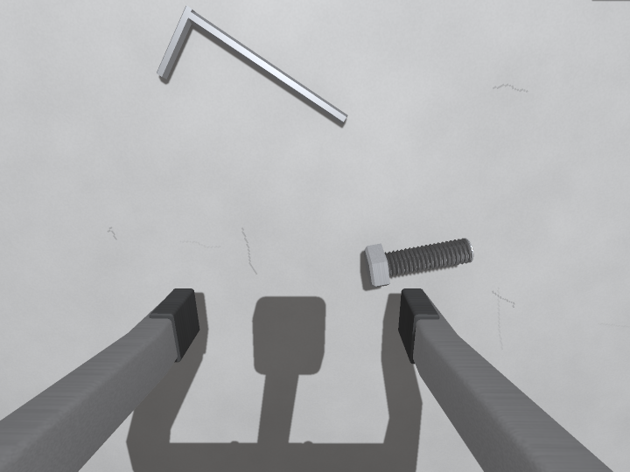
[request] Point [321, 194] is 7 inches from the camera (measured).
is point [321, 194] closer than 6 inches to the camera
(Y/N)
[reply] N
